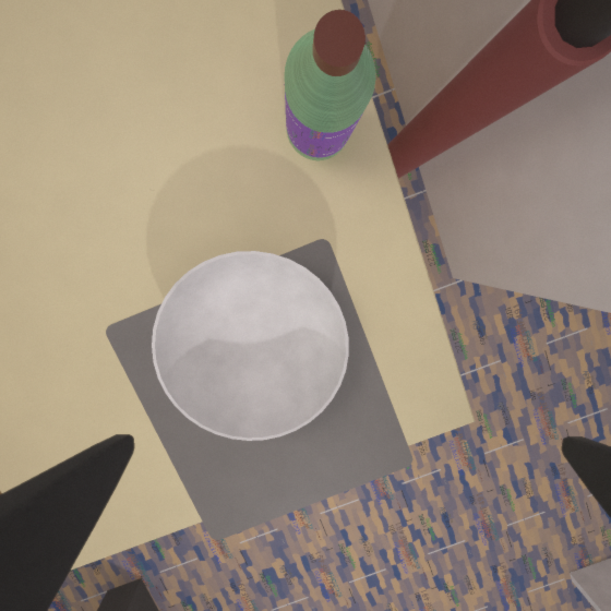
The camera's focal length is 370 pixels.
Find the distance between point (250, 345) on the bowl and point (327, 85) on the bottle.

26.3 centimetres or so.

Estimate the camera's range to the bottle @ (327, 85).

About 24.1 centimetres.

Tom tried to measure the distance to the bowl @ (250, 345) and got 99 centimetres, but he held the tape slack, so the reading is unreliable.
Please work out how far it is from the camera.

41.1 centimetres, roughly.

